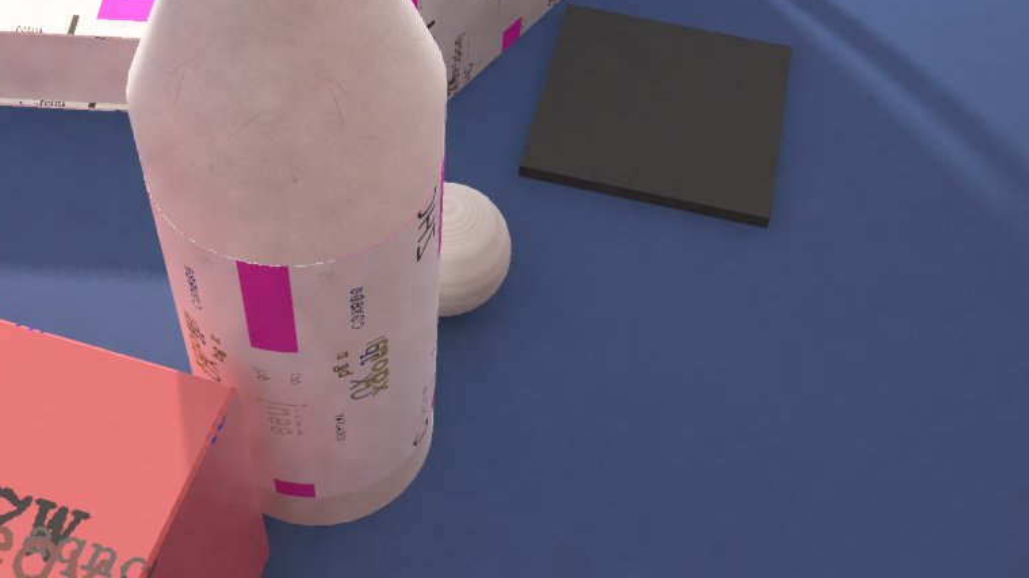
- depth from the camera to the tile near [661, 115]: 37.6cm
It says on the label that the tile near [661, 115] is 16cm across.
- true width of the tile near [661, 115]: 16cm
